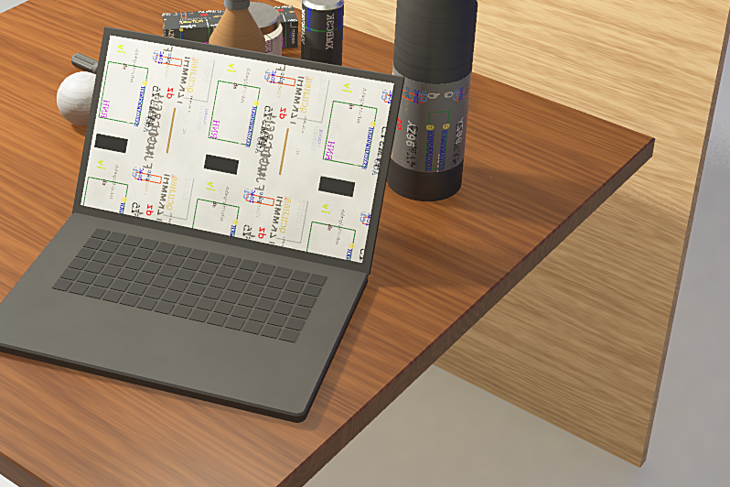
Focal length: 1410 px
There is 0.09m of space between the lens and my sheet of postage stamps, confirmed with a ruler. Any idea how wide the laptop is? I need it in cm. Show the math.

Depth ≈ 152.5 cm
Endpoints: (77, 184), (372, 255)
Apparent span = √((372 - 77)² + (255 - 184)²) = 303 px
True span = depth × apparent span / focal length = 152.5 × 303 / 1410 = 32.8 cm
